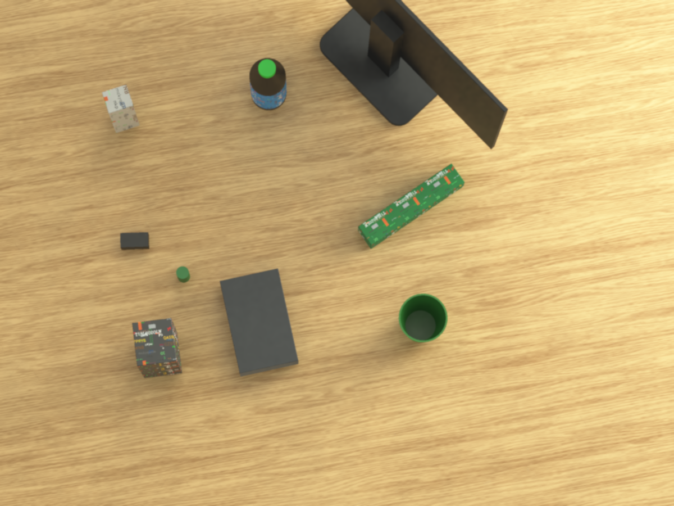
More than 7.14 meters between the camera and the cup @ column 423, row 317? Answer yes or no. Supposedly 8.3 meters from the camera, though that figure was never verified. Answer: No.
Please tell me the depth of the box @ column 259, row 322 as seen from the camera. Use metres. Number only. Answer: 4.5
